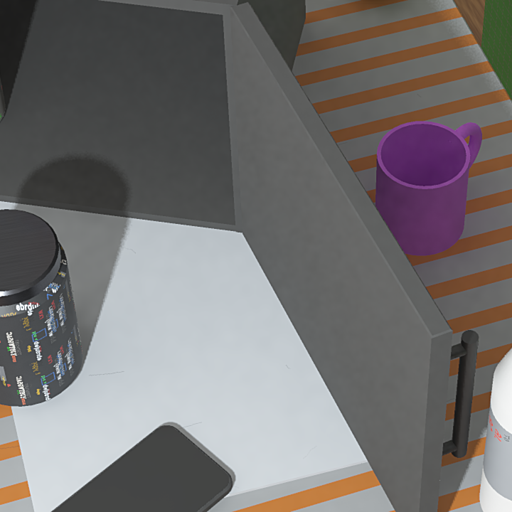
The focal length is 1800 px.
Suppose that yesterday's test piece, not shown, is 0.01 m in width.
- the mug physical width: 0.07 m
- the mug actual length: 0.1 m
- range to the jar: 1.22 m
